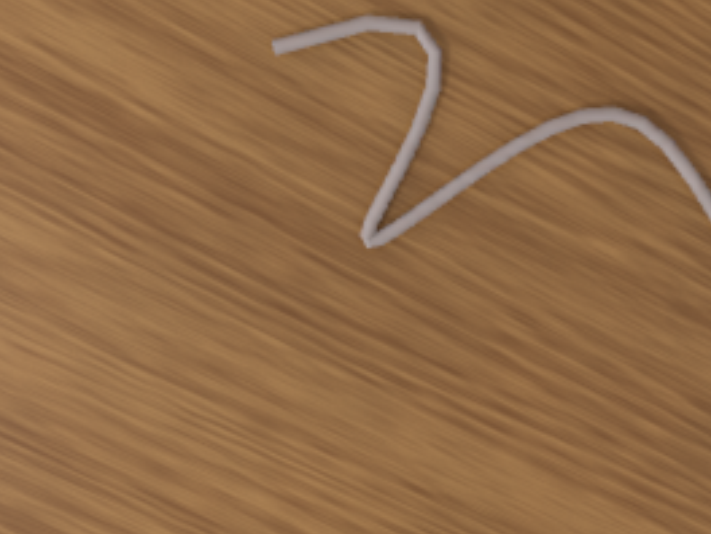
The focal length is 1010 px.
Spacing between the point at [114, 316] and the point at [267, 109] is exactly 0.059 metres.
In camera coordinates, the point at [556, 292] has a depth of 0.231 metres.
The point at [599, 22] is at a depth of 0.216 metres.
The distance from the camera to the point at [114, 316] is 0.23 metres.
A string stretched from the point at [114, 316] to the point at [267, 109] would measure 0.059 metres.
